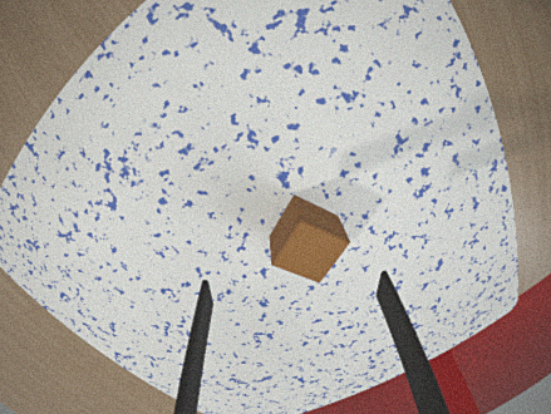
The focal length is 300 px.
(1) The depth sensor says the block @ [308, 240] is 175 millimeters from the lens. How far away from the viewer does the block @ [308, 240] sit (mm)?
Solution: 175 millimeters
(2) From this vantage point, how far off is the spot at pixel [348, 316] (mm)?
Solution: 259 millimeters
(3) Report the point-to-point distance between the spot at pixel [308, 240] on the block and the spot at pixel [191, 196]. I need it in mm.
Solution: 84 millimeters
